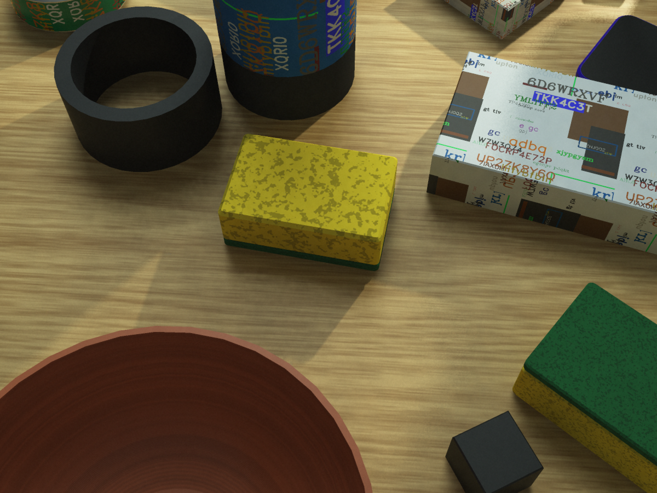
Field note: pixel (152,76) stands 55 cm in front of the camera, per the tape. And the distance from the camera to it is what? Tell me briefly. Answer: Using the given value, 55 cm.
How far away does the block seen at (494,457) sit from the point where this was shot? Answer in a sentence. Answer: The camera is 37.8 cm from the block seen at (494,457).
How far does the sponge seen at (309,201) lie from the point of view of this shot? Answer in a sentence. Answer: The camera is 45.3 cm from the sponge seen at (309,201).
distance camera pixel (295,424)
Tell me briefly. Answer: 37.6 cm.
